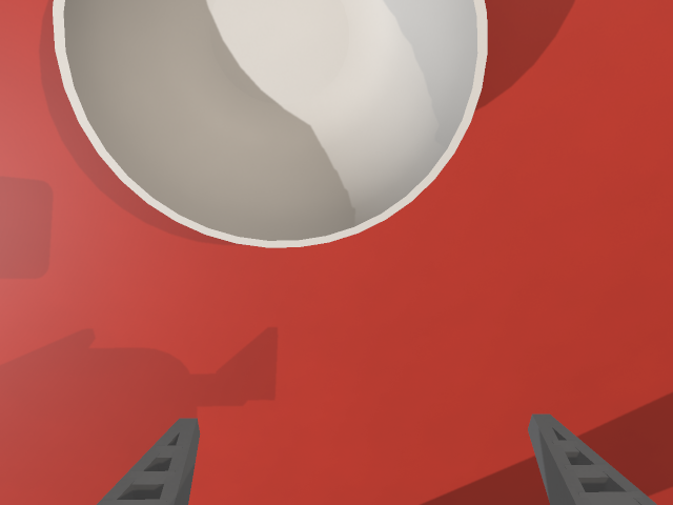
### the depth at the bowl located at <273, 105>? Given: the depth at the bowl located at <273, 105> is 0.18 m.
0.18 m

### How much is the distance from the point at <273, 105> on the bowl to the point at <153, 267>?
approx. 0.078 m

